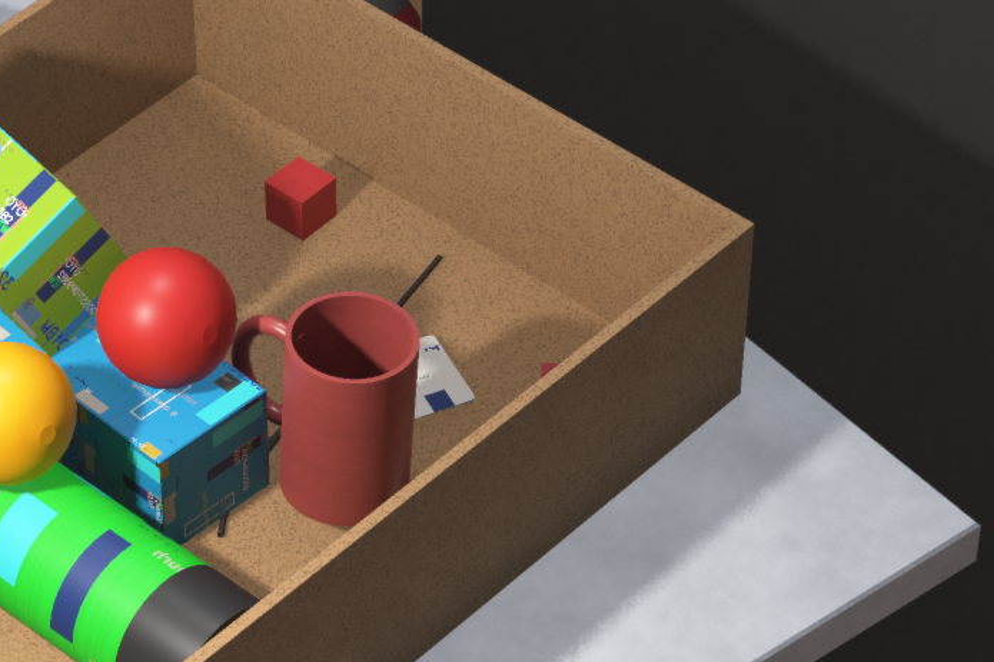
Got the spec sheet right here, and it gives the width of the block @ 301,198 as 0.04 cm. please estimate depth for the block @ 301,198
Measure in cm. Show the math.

0.04 cm can't be right, so I'll go by the picture.
Real span ≈ 4.3 cm
Endpoints: (268, 178), (333, 217)
Span in pixels = √((333 - 268)² + (217 - 178)²) = 76 px
Focal length ≈ 4030 px
Depth = focal length · real span / span in pixels = 4030 · 4.3 / 76 = 228.0 cm
